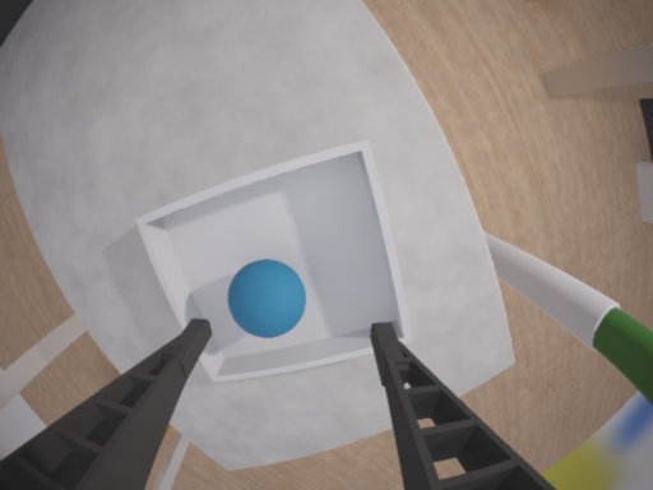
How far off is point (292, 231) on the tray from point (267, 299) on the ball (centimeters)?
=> 7.3 cm.
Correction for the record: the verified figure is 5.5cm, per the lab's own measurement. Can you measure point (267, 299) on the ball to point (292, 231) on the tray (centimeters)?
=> 5.5 cm.
